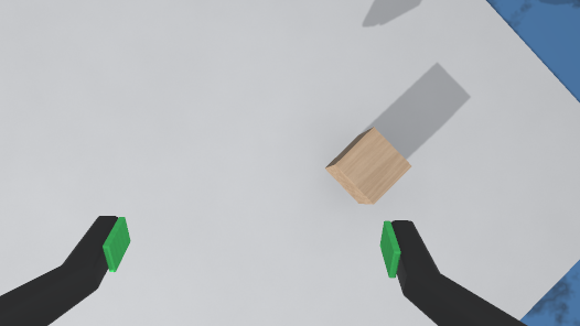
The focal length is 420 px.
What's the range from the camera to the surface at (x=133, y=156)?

Roughly 212 mm from the viewpoint.

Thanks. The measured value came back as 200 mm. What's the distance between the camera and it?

That's 200 mm.

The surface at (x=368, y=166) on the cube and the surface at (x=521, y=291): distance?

107 mm

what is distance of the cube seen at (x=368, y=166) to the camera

It's 187 mm away.

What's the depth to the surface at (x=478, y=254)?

Depth: 215 mm.

